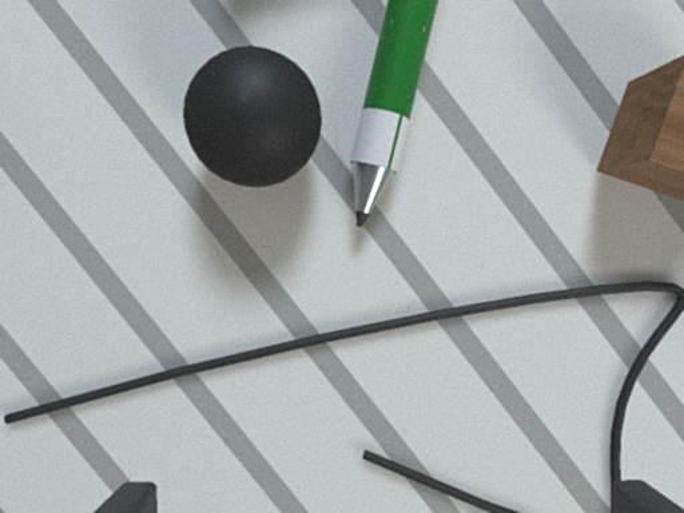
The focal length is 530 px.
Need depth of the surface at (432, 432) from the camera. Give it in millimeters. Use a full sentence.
Relative to the camera, the surface at (432, 432) sits at a depth of 181 millimeters.
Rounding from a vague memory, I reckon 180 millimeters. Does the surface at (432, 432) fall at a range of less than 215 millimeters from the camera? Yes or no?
Yes.
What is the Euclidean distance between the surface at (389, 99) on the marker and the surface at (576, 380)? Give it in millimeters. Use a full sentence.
The 3D distance between the surface at (389, 99) on the marker and the surface at (576, 380) comes to 113 millimeters.
